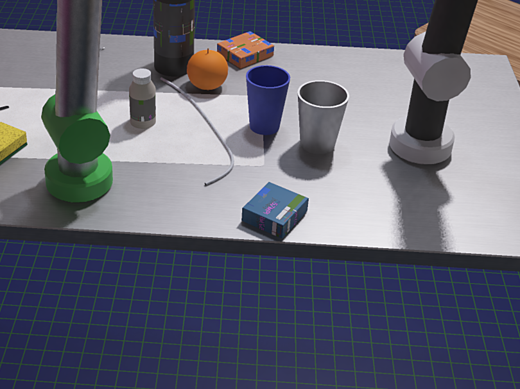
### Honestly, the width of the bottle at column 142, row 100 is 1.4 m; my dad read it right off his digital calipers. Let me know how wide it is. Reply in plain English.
I think there's been a mix-up: it looks like 0.04 m, not 1.4 m.

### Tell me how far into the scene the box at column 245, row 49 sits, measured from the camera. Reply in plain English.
Depth: 1.71 m.

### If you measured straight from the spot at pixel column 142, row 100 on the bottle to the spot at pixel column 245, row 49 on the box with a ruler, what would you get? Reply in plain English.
Straight line: 0.3 m.

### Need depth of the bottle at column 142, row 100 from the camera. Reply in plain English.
Around 1.49 m.

